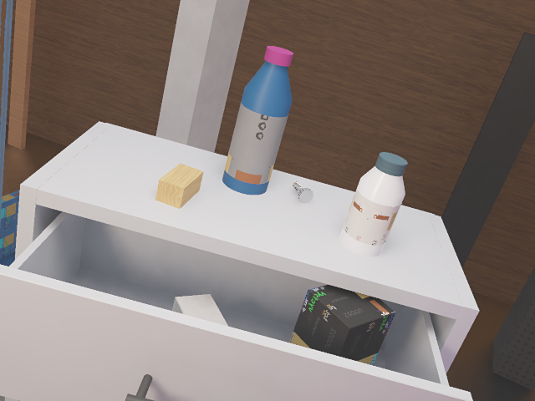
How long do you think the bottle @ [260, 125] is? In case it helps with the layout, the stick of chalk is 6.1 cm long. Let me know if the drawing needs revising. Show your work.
Distance from the camera ~ 63.1 cm
Edge pixels: (240, 192), (281, 49)
Size in pixels = sqrt((281 - 240)**2 + (192 - 49)**2) = 149 px
Focal length ~ 560 px
Real size = distance from the camera * size in pixels / focal length = 63.1 * 149 / 560 = 16.8 cm
